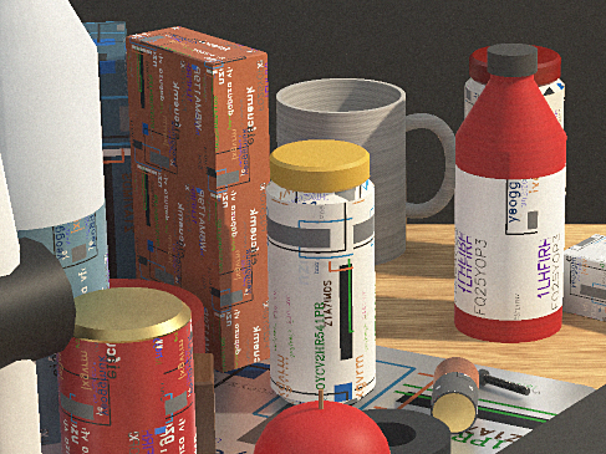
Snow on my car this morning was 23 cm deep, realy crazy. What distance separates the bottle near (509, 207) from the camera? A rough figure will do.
roughly 133 cm

